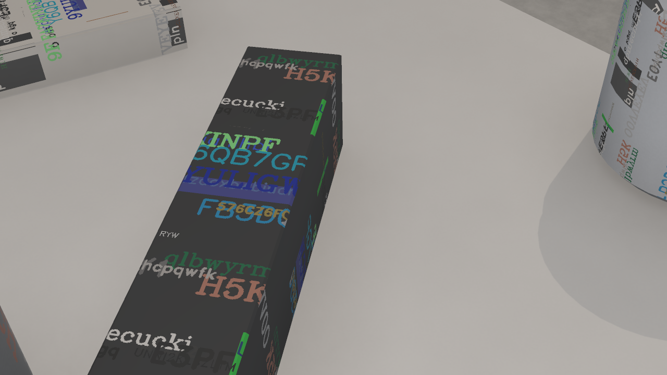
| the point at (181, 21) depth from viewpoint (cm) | 39 |
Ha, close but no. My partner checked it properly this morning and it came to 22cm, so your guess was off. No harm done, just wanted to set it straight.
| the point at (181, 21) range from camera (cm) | 22 |
